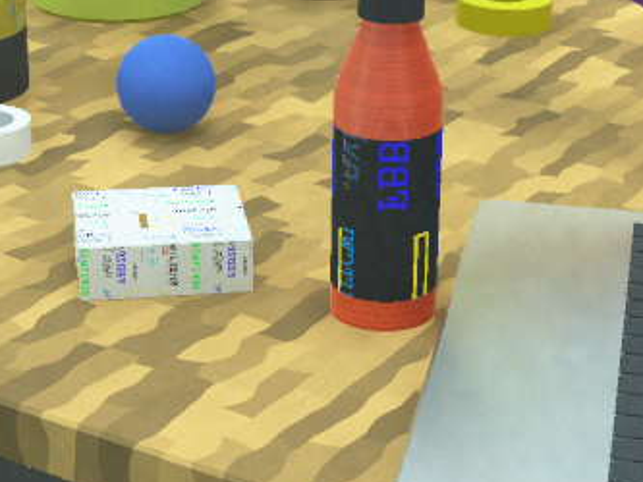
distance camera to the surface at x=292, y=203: 106 cm
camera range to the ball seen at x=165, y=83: 112 cm
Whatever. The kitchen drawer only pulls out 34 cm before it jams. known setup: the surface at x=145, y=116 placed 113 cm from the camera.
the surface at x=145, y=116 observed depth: 113 cm
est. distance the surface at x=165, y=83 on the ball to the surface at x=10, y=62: 12 cm
